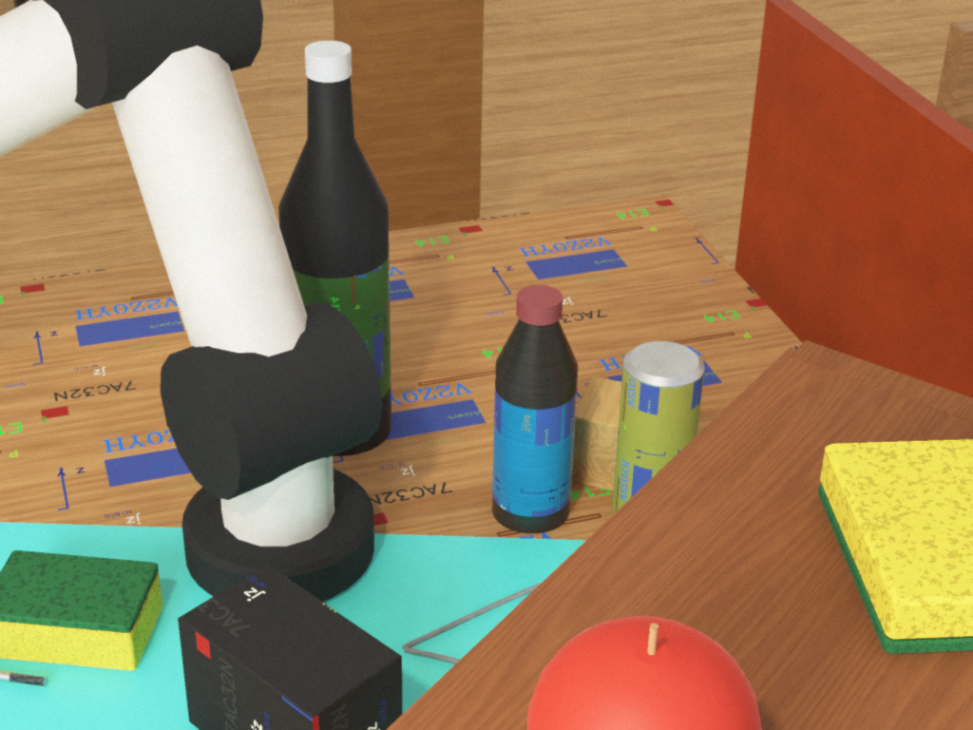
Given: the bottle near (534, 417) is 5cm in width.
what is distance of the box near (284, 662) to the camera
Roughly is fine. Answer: 82cm.
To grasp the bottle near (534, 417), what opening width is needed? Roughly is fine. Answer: 5cm.
